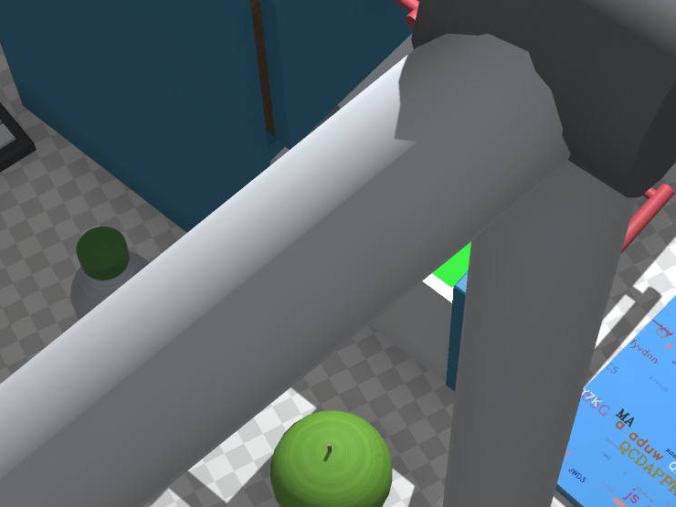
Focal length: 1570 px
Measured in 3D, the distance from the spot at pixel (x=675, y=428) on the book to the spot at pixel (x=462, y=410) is 40.3 centimeters.
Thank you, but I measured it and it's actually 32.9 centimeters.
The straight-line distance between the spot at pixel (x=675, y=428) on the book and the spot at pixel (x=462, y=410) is 32.9 centimeters.
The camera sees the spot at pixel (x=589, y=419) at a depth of 86.2 centimeters.
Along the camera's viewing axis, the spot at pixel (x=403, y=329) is 86 centimeters out.
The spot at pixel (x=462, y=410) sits 56.3 centimeters from the camera.
